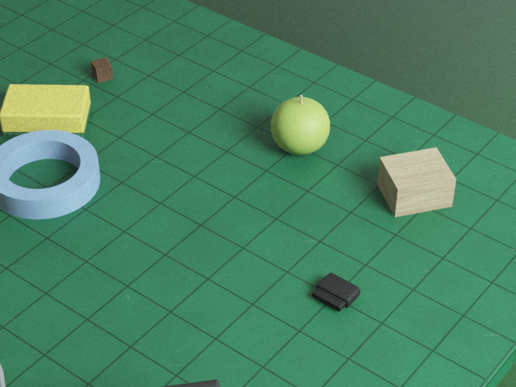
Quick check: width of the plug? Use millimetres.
~36 millimetres

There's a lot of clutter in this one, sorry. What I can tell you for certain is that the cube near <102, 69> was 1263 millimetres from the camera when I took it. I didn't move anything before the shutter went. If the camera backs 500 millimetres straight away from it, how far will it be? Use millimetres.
1763 millimetres

